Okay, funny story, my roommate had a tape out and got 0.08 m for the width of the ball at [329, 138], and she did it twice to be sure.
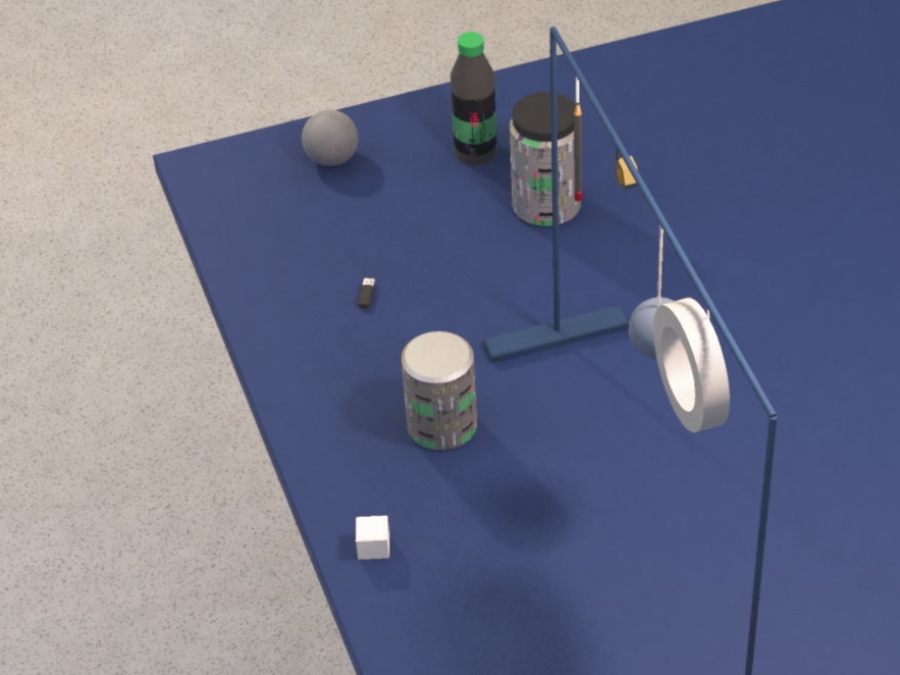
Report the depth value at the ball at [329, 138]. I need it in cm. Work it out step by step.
Physical size = 8.0 cm (your figure)
Edge pixels: (302, 138), (357, 138)
Apparent size = 357 - 302 = 55 px
Focal length ≈ 2120 px
Distance from the camera = focal length * physical size / apparent size = 2120 * 8.0 / 55 = 308.4 cm
